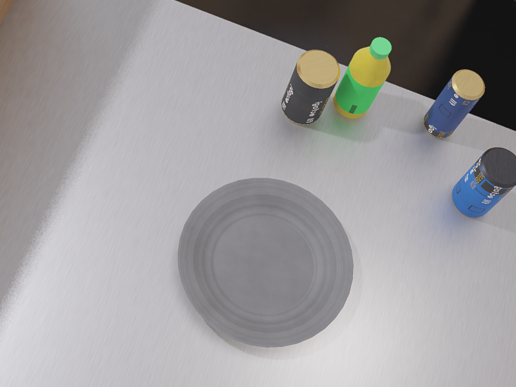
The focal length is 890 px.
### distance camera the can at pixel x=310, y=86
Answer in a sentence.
I'd estimate 4.3 ft.

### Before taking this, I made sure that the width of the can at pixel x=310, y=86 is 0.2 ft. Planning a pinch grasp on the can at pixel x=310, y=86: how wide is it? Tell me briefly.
Based on your figure, 0.2 ft.

